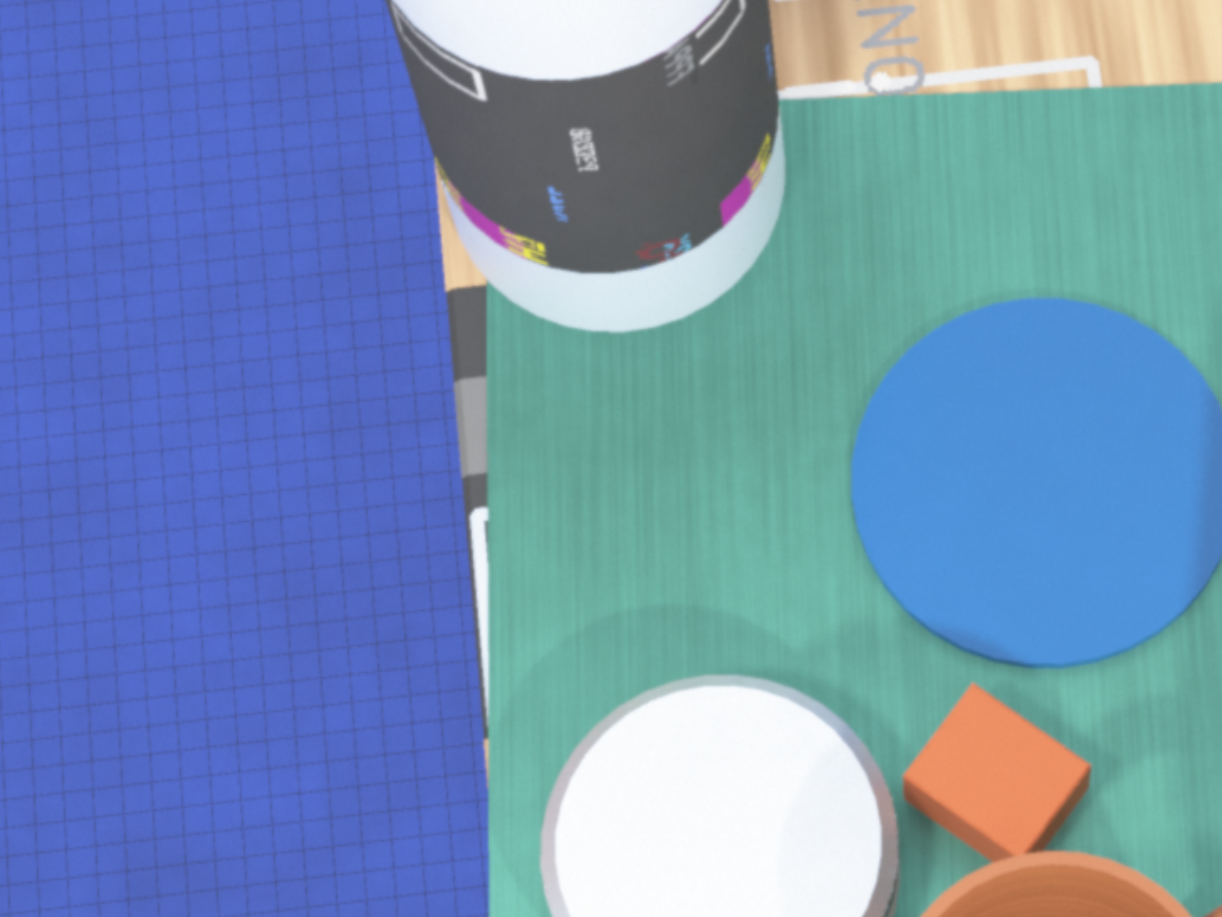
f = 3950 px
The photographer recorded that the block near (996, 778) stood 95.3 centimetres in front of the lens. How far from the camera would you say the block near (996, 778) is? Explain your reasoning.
Depth = 95.3 cm (from the question)
Answer: 95.3 cm
